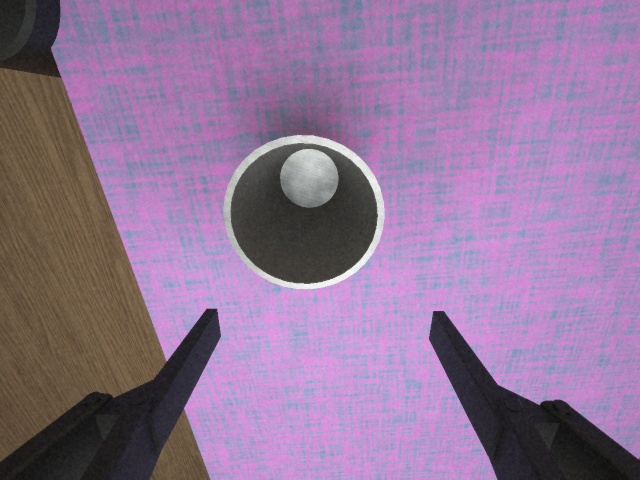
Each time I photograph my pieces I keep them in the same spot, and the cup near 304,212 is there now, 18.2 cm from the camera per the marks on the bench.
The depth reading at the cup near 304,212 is 18.2 cm.
